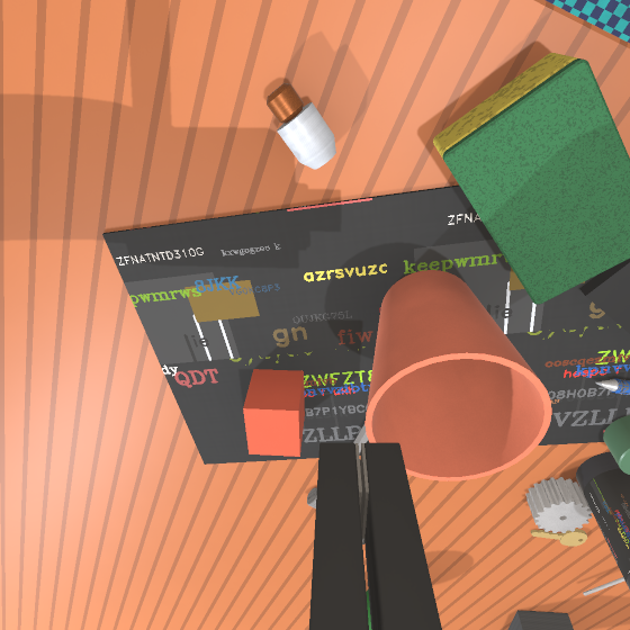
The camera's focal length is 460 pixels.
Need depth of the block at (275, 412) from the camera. The camera is 287 millimeters from the block at (275, 412).
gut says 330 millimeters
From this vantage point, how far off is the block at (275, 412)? Its depth is about 287 millimeters.
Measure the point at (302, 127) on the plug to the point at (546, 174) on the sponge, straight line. It's about 110 millimeters.
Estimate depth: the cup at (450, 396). Approximately 261 millimeters.
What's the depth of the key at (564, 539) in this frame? Close to 403 millimeters.
